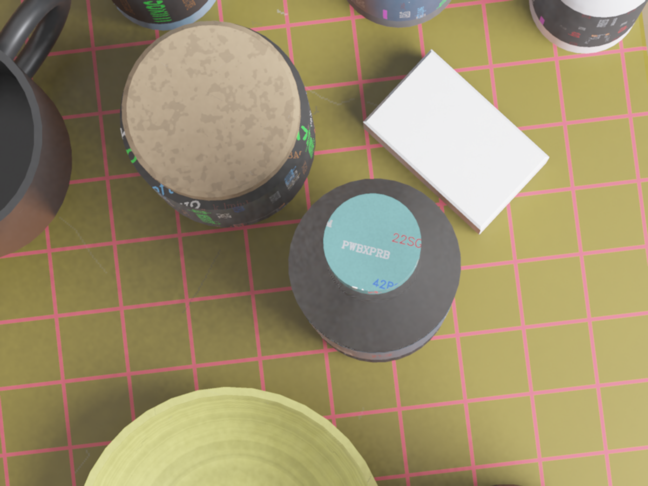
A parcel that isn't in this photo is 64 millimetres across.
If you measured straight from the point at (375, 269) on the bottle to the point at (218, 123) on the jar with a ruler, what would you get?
approx 156 millimetres

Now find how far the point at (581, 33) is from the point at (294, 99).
Approximately 128 millimetres.

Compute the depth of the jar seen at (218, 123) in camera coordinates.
Roughly 837 millimetres.

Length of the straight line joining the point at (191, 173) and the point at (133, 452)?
roughly 132 millimetres

